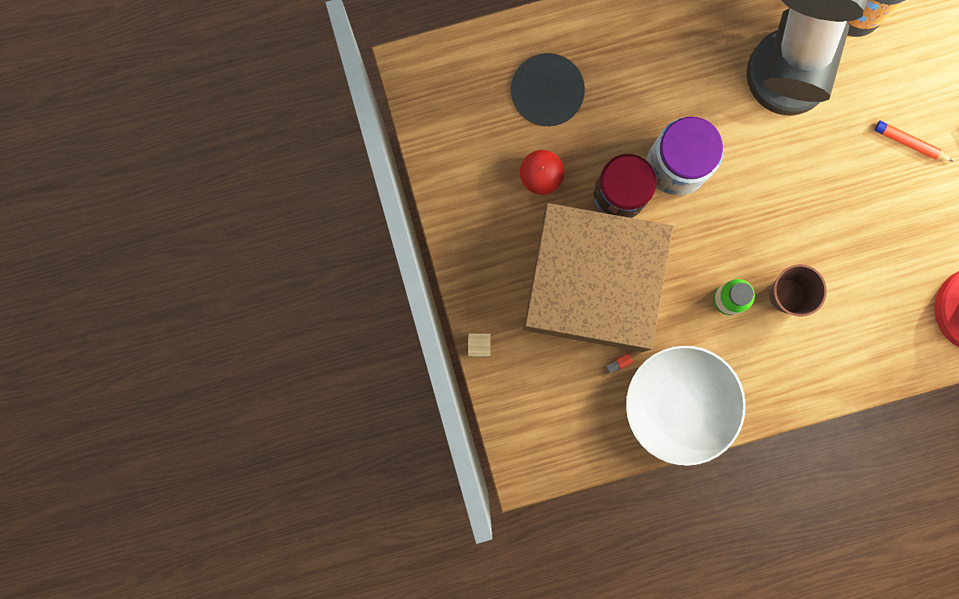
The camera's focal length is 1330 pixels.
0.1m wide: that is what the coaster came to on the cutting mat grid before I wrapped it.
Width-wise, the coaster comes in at 0.1m.
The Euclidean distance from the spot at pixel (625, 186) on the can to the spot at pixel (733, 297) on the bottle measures 0.2m.
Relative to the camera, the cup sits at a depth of 1.8m.
